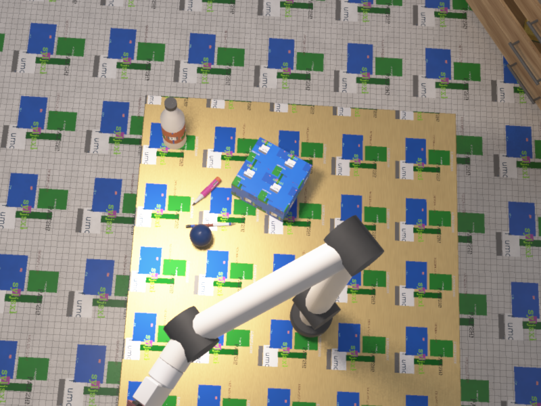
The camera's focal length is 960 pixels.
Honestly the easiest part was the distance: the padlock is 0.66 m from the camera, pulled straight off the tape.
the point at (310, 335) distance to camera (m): 2.3
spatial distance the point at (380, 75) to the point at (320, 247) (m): 1.6
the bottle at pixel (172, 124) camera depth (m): 2.3
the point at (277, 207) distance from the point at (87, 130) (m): 1.1
